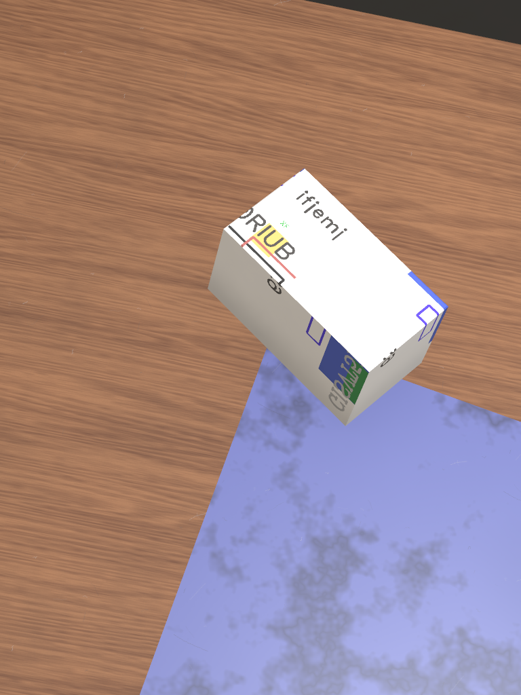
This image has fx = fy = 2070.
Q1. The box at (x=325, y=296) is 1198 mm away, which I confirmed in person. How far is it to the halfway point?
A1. 599 mm

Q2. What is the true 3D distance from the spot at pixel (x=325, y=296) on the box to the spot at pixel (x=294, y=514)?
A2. 129 mm

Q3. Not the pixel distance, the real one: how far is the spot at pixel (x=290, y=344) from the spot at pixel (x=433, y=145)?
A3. 199 mm

